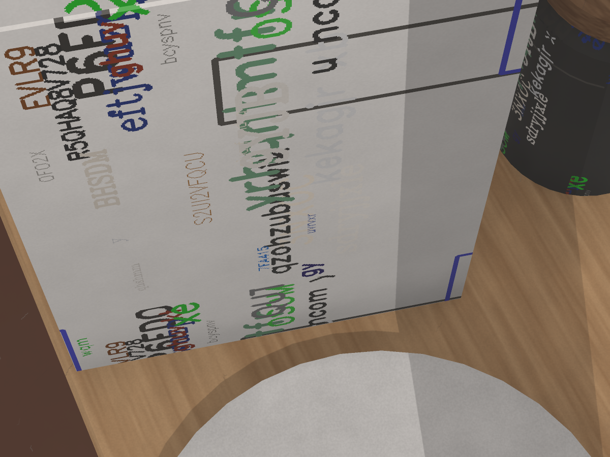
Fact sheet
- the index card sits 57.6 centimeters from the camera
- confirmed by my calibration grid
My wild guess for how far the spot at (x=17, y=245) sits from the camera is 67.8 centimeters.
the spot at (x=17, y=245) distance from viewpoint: 55.4 centimeters
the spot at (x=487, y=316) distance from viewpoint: 54.1 centimeters
